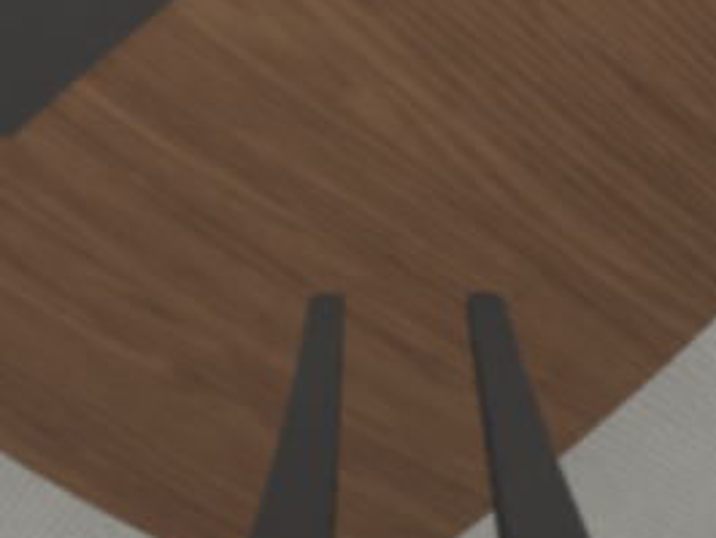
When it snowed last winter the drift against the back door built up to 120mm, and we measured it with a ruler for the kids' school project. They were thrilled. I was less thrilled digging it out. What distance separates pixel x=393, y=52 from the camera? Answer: About 428mm.
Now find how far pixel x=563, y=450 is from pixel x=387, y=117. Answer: About 313mm.
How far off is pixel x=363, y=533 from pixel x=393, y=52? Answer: About 426mm.
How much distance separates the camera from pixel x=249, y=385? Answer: About 567mm.
